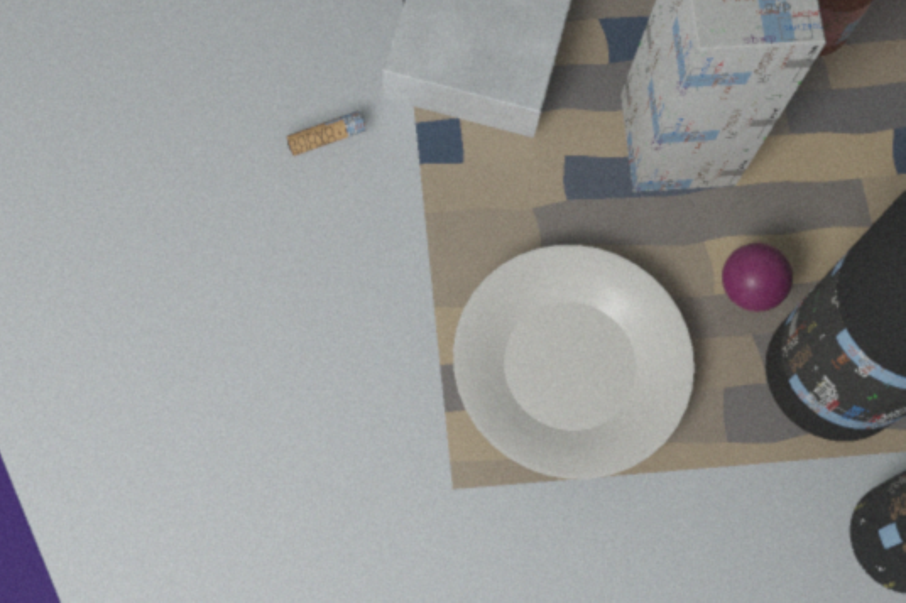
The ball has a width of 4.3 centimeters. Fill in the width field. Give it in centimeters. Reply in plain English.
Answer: 4.3 centimeters
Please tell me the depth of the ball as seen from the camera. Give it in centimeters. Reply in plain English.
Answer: 97.7 centimeters.
